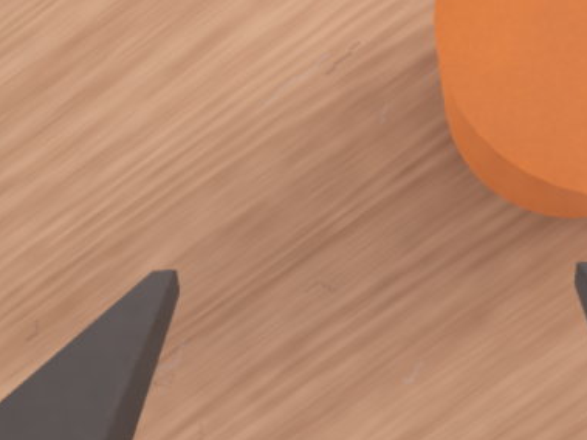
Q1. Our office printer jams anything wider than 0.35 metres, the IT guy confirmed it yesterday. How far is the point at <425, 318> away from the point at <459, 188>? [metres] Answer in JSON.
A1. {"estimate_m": 0.026}

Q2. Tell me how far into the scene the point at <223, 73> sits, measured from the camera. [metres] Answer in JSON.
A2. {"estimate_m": 0.156}

